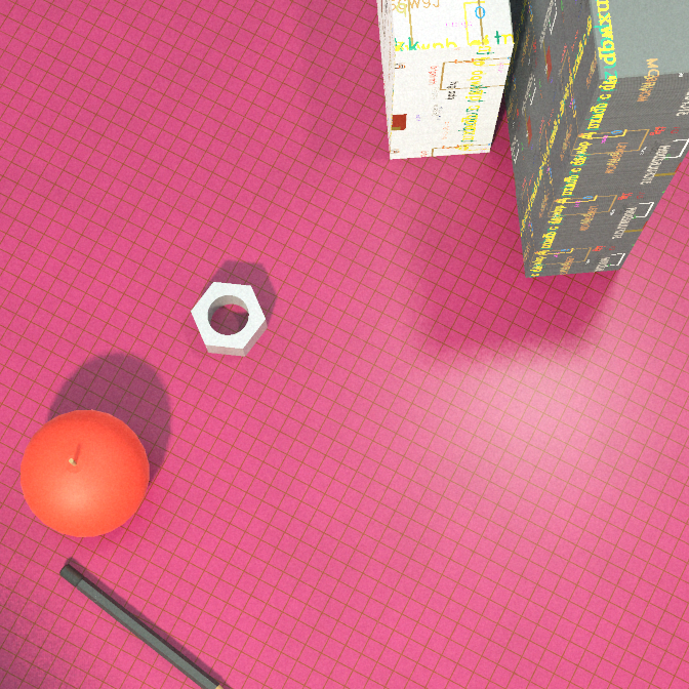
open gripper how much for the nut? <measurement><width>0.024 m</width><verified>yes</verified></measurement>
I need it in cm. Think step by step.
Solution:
Real span = 2.4 cm (as stated)
There's nothing to calculate: the width is 2.4 cm.
